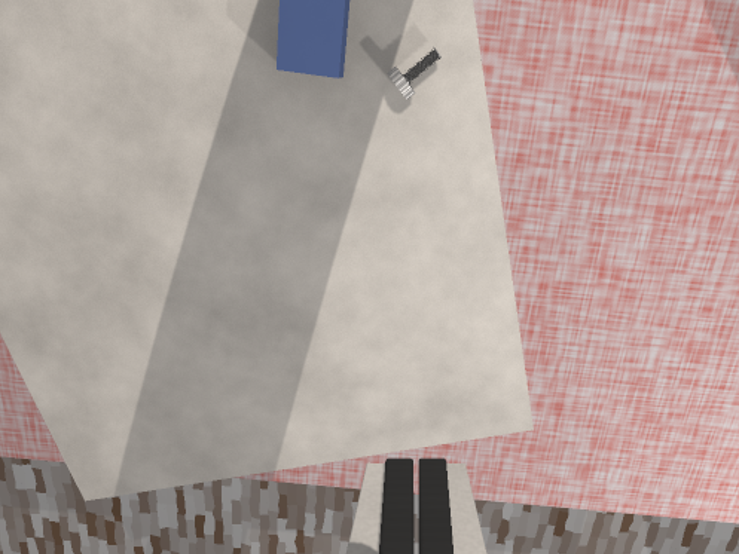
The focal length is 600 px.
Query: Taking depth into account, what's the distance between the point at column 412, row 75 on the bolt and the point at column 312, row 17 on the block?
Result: 6.4 centimetres.
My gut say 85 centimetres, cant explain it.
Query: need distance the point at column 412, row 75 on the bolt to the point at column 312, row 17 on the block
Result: 6.4 centimetres.
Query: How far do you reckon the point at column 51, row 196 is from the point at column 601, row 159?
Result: 36.2 centimetres.
